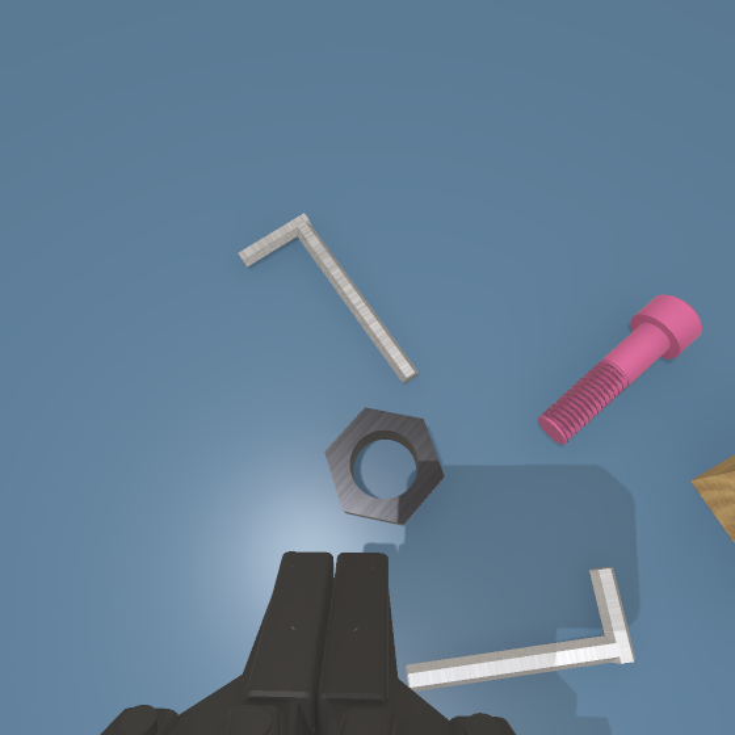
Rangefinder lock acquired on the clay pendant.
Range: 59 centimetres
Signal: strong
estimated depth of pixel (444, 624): 18 centimetres.
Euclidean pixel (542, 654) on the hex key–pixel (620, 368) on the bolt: 9 centimetres.
